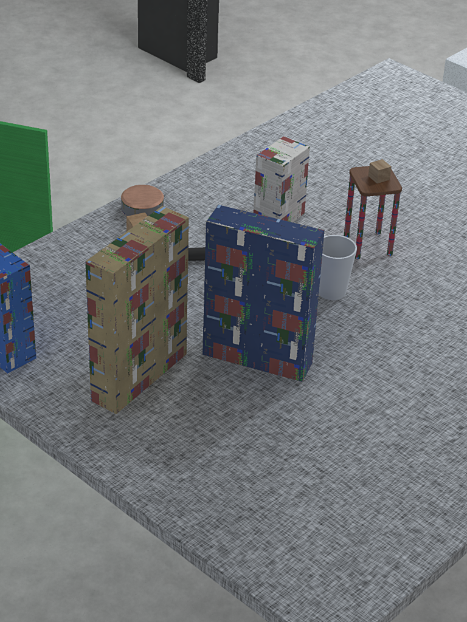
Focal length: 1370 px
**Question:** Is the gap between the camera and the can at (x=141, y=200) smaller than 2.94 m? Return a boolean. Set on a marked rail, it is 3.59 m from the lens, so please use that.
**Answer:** False.

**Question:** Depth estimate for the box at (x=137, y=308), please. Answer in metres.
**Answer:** 2.9

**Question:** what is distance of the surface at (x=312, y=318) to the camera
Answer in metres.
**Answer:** 3.05

